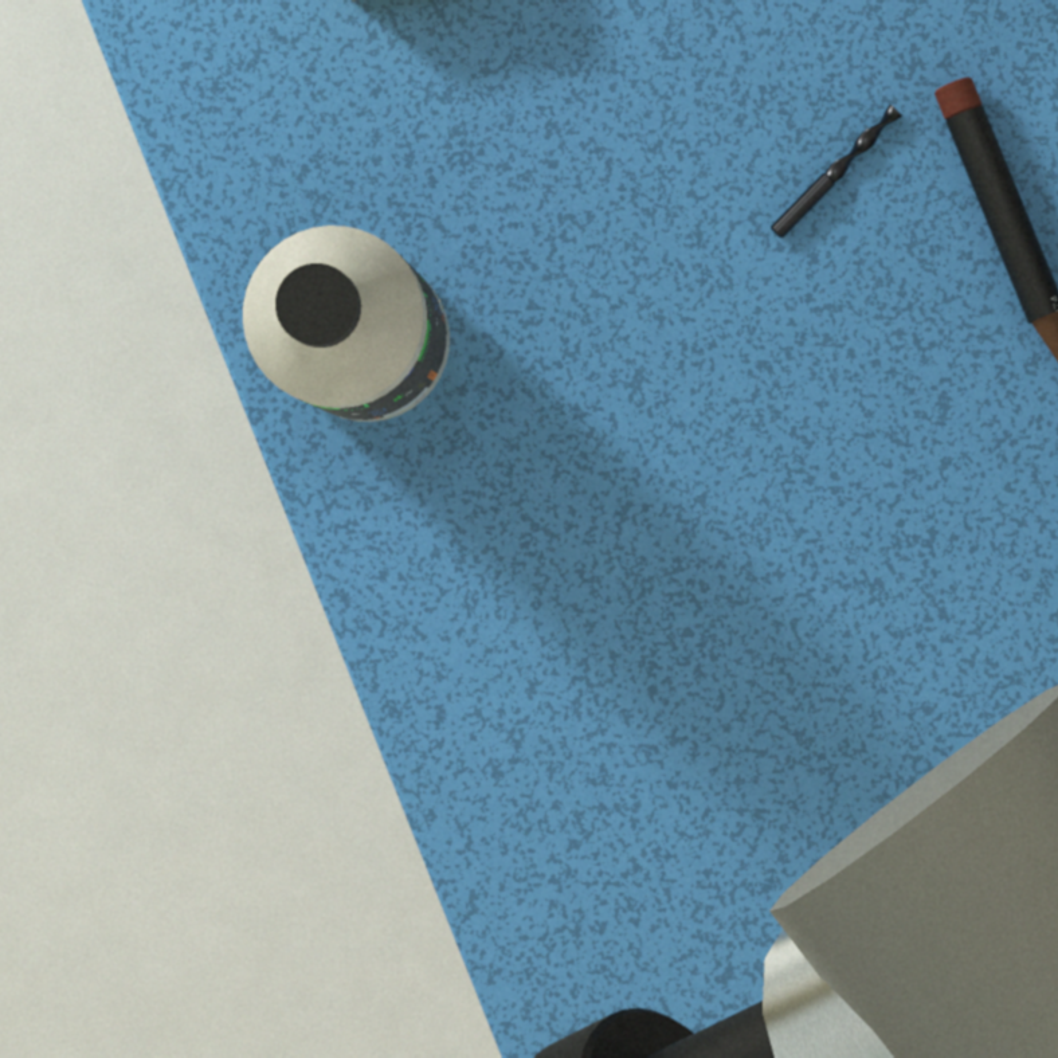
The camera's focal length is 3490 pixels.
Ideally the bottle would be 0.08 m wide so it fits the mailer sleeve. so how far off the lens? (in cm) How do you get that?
Real size ≈ 6.6 cm
Endpoints: (282, 389), (408, 263)
Apparent size = √((408 − 282)² + (389 − 263)²) = 178 px
Distance from the camera = focal length × real size / apparent size = 3490 × 6.6 / 178 = 129.4 cm
